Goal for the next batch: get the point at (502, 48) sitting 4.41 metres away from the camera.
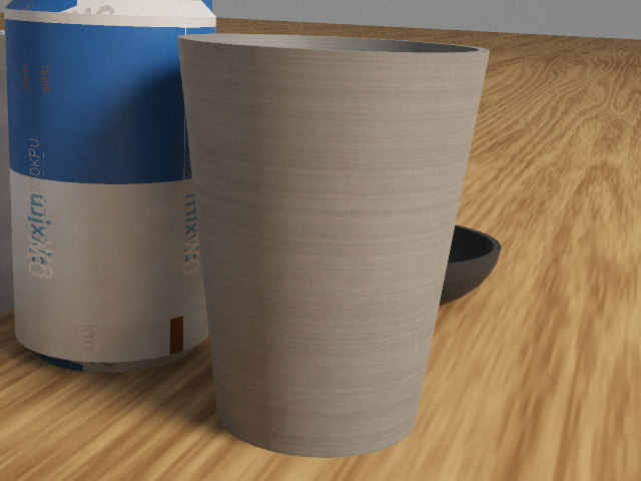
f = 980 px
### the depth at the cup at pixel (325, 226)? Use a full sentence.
Relative to the camera, the cup at pixel (325, 226) sits at a depth of 0.25 metres.

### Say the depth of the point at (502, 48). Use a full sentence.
Measured from the camera, the point at (502, 48) is 2.9 metres away.

